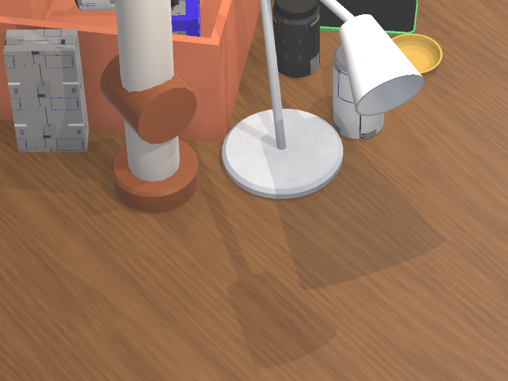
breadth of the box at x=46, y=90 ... 0.09 m
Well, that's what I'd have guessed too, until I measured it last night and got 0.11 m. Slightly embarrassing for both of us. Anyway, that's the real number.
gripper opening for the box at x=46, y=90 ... 0.11 m
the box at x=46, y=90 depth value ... 2.87 m
